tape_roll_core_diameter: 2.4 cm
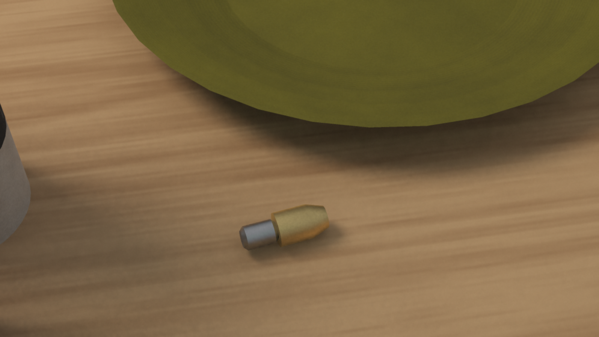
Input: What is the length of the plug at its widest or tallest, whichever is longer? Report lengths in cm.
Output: 3.5
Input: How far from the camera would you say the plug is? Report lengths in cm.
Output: 35
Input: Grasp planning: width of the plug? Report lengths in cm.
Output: 1.3
